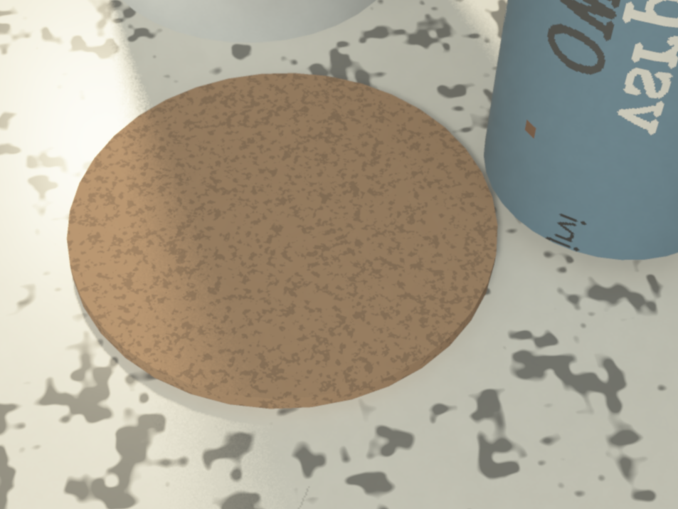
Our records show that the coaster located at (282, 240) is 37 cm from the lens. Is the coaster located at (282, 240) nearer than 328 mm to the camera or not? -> no
